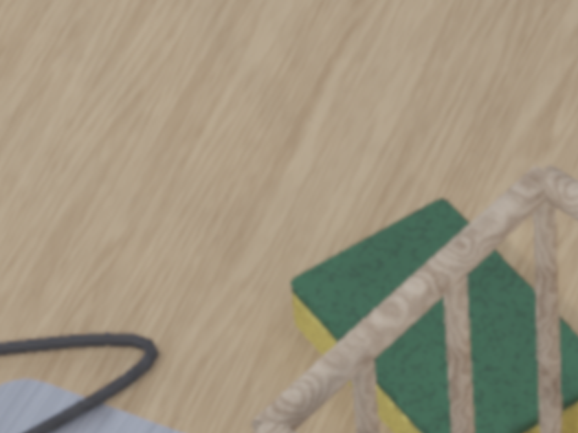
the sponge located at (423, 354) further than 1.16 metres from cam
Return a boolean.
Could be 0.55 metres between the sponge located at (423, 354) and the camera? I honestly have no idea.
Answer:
true
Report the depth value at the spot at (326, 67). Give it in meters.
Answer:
1.67
